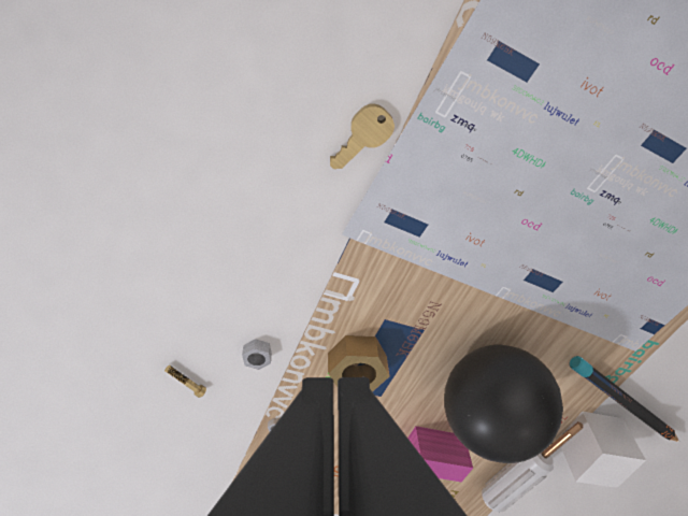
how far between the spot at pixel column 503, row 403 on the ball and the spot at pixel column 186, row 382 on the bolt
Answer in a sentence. The vector from the spot at pixel column 503, row 403 on the ball to the spot at pixel column 186, row 382 on the bolt has a length of 19.1 cm.
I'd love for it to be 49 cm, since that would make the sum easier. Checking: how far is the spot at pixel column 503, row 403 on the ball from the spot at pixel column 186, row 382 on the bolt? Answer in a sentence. The direct distance between the spot at pixel column 503, row 403 on the ball and the spot at pixel column 186, row 382 on the bolt works out to 19.1 cm.
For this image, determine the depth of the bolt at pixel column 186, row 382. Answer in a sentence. The distance from the camera to the bolt at pixel column 186, row 382 is 33.5 cm.
